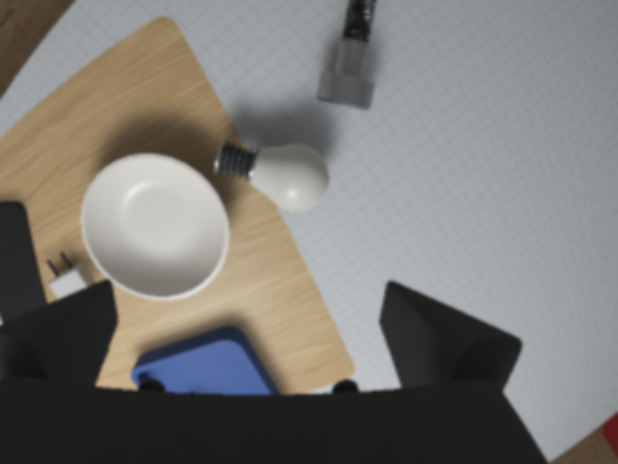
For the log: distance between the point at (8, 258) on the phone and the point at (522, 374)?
0.572 metres
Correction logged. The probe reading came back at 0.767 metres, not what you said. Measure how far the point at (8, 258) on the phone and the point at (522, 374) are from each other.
0.767 metres
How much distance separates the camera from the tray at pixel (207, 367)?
0.46 metres
